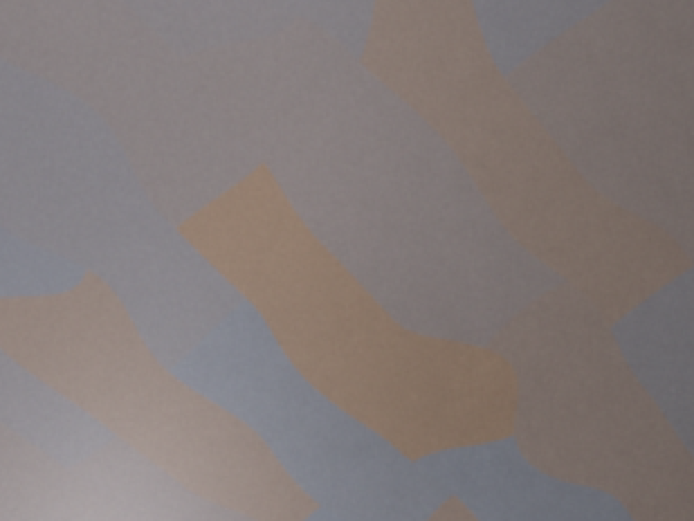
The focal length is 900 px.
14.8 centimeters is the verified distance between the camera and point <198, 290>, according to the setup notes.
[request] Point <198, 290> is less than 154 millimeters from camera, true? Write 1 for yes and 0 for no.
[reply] 1
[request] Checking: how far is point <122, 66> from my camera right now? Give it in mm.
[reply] Approximately 134 millimeters
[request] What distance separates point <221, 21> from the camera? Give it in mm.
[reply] Approximately 131 millimeters
